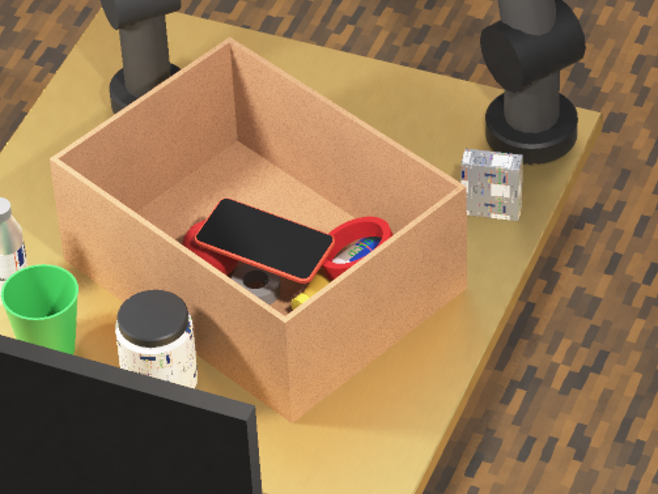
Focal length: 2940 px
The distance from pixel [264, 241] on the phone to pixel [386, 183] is 0.17 meters.
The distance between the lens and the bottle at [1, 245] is 3.51 meters.
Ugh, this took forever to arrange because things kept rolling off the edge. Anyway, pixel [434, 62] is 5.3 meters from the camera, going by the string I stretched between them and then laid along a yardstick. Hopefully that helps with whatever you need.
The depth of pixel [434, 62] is 5.3 meters.
